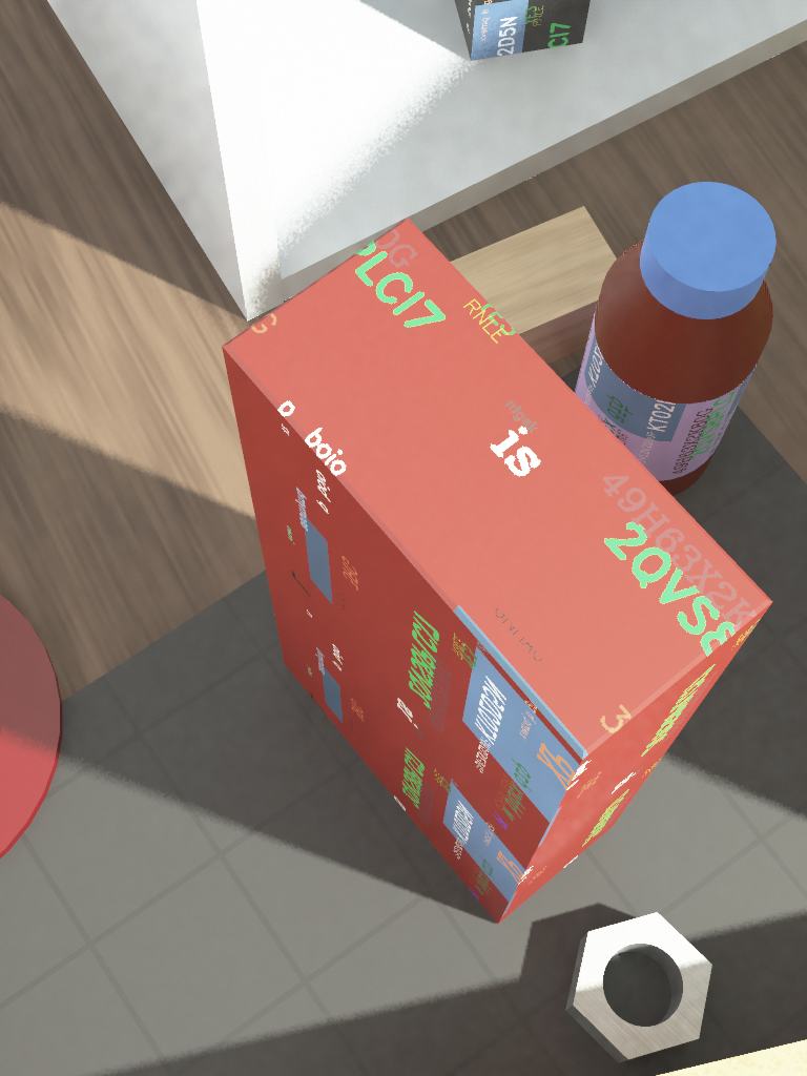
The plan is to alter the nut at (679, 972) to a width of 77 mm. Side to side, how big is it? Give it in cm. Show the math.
Distance ≈ 39.5 cm
Endpoints: (566, 1008), (711, 965)
Apparent span = √((711 − 566)² + (1008 − 965)²) = 151 px
Focal length ≈ 1560 px
Real span = distance × apparent span ÷ focal length = 39.5 × 151 ÷ 1560 = 3.8 cm
